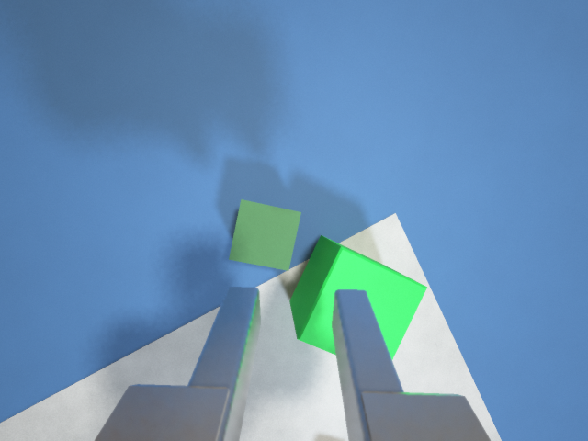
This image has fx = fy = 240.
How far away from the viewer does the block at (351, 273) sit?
It's roughly 0.119 m from the lens.
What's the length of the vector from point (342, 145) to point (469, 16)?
Estimated: 0.126 m.
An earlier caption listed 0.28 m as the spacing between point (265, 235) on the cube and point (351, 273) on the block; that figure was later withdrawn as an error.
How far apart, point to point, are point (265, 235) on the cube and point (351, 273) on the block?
I get 0.049 m.
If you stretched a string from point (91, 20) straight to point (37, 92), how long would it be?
approx 0.054 m
